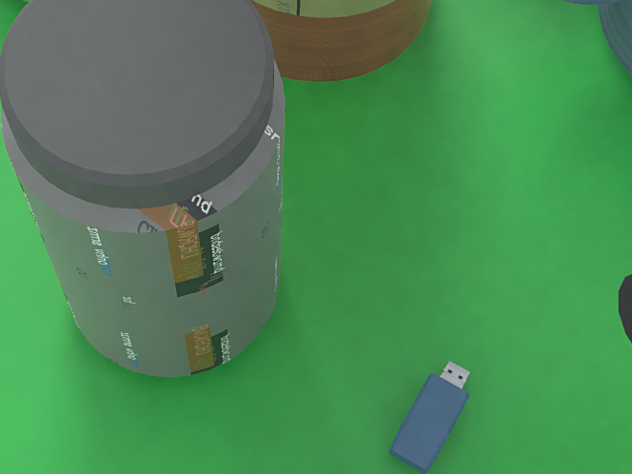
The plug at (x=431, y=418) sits 364 mm from the camera.
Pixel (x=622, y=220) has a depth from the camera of 402 mm.
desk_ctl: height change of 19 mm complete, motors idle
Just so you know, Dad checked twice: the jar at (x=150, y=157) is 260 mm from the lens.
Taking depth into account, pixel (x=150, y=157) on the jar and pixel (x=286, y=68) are 171 mm apart.
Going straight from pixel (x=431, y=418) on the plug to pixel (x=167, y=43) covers 159 mm.
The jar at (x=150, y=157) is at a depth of 260 mm.
